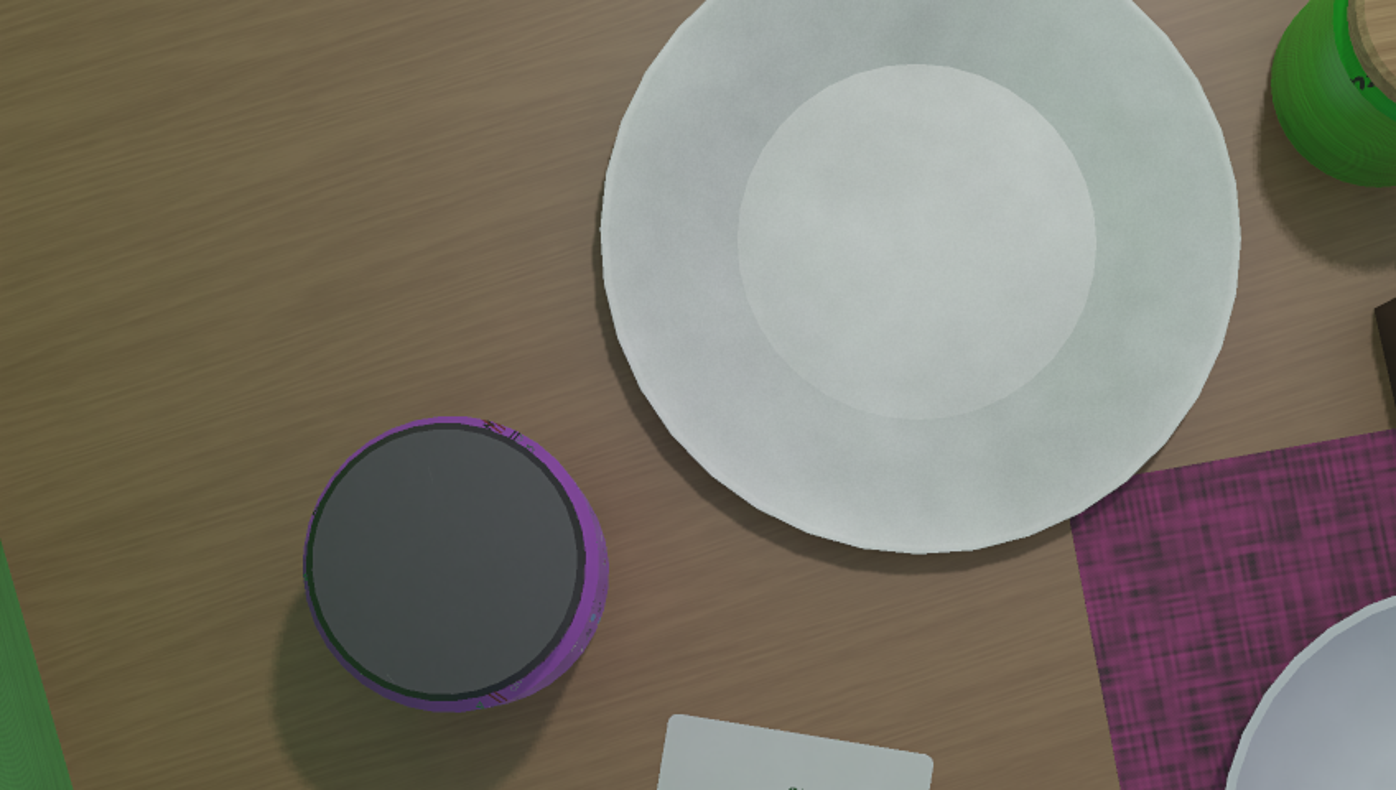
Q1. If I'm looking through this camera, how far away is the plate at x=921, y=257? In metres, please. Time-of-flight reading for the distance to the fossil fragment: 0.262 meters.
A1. Its depth is about 0.944 meters.

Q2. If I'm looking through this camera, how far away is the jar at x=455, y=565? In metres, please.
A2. Close to 0.821 meters.

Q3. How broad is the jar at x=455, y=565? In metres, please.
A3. I'd estimate 0.085 meters.

